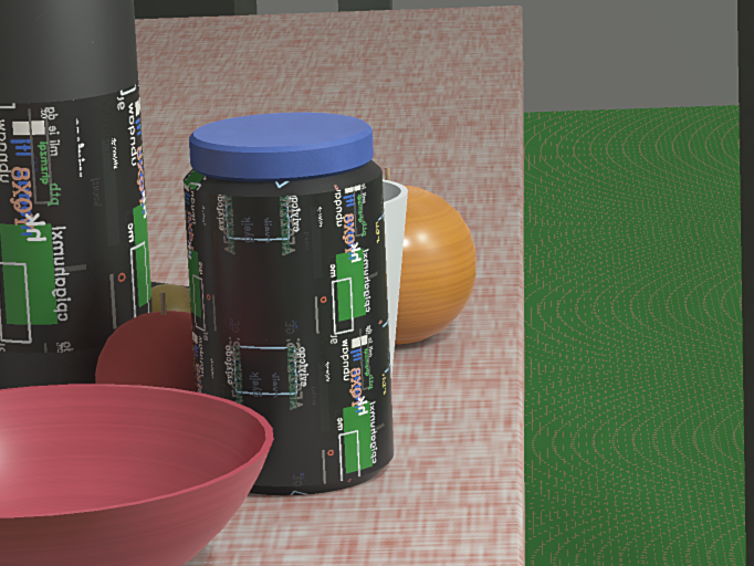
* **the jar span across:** 0.3 ft
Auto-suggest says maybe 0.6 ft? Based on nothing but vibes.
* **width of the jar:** 0.3 ft
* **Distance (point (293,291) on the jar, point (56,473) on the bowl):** 0.4 ft
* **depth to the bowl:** 4.6 ft
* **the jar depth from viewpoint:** 4.6 ft
